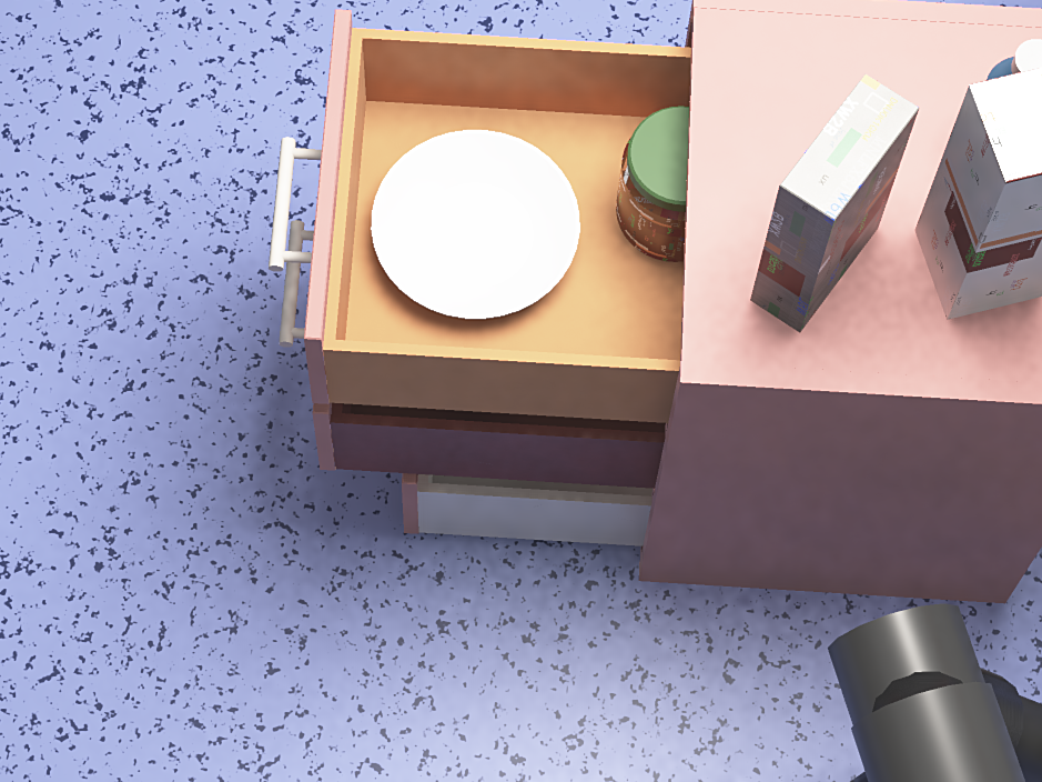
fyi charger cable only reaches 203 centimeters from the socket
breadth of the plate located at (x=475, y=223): 15 centimeters.
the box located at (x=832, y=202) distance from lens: 164 centimeters.
